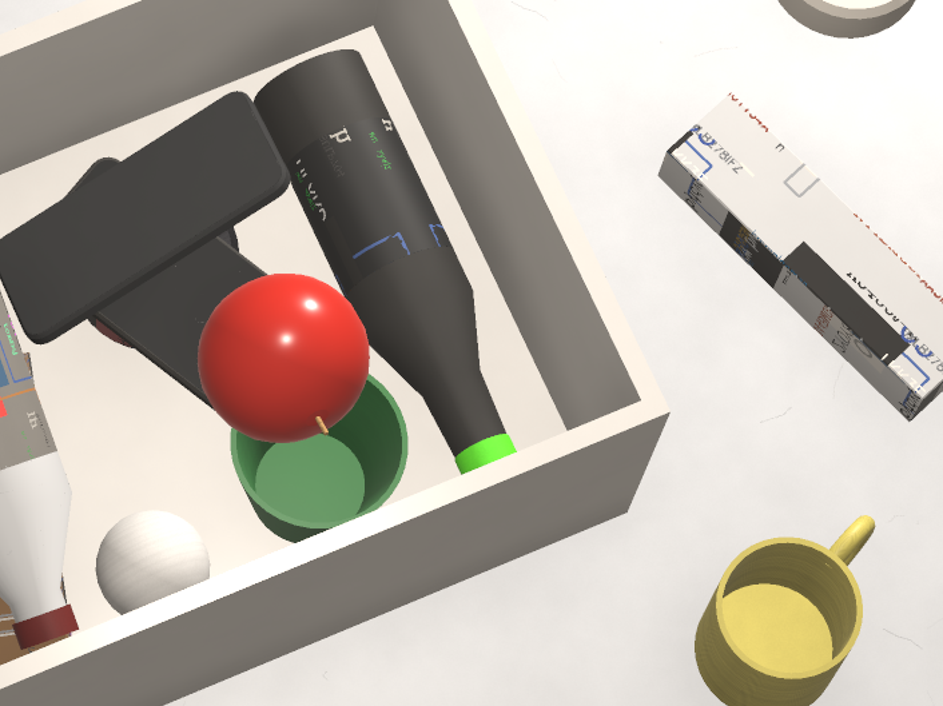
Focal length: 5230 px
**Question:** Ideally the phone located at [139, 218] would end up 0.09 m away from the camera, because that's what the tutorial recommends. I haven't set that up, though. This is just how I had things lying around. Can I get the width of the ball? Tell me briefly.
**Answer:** I'd estimate 0.05 m.

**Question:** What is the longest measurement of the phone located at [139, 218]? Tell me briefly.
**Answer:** It's about 0.15 m long.

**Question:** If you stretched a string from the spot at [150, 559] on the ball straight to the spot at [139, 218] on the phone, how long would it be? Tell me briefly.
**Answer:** It's about 0.17 m.

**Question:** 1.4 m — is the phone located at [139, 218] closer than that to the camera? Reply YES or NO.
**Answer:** NO

